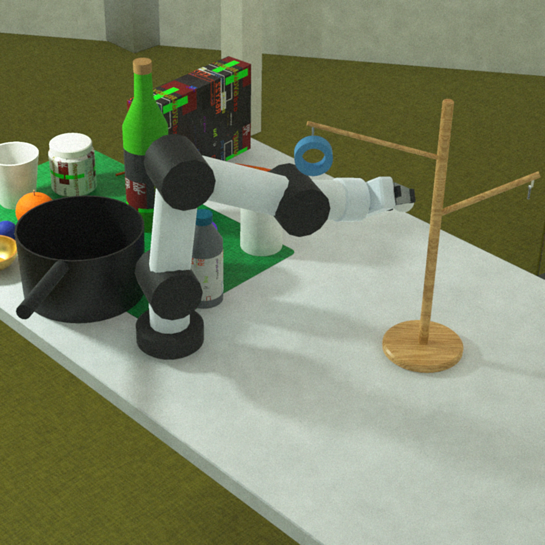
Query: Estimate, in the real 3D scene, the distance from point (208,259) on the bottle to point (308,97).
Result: 2.93m
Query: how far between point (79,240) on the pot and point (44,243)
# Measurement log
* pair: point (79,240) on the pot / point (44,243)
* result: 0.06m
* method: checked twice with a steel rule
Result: 0.06m
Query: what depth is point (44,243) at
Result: 1.91m
